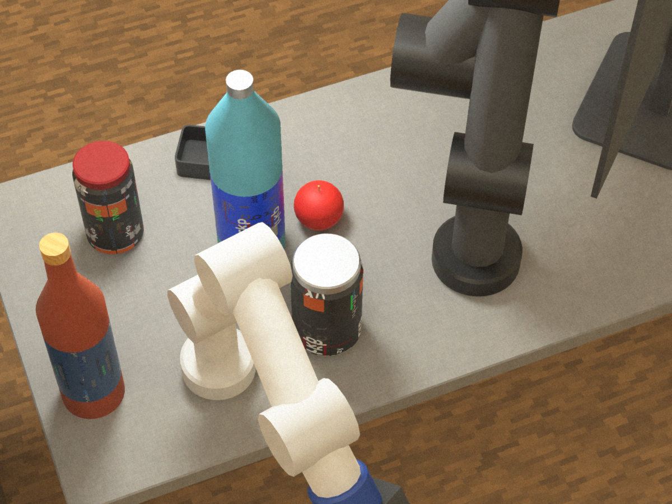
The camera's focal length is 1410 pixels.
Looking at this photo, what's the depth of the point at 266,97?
2.79m
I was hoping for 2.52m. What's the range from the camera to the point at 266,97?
2.79m
